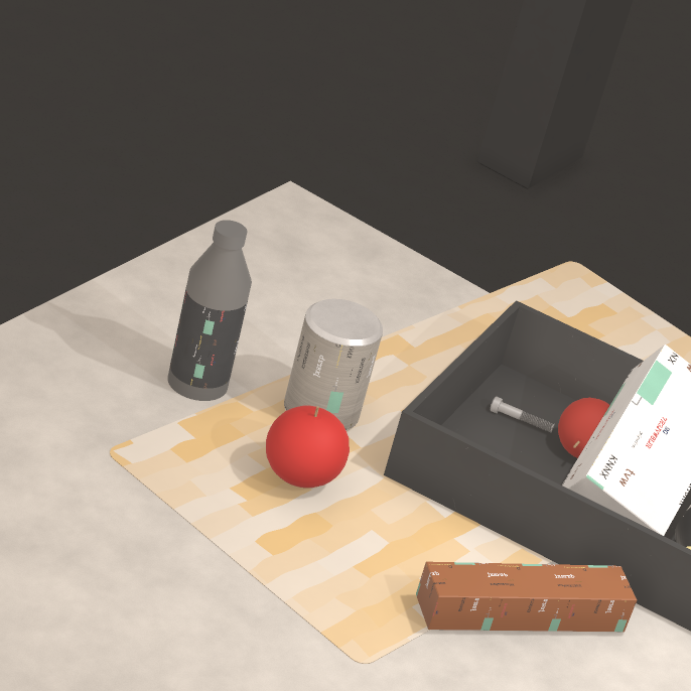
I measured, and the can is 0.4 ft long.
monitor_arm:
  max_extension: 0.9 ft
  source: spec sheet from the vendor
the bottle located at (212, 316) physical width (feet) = 0.2
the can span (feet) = 0.4
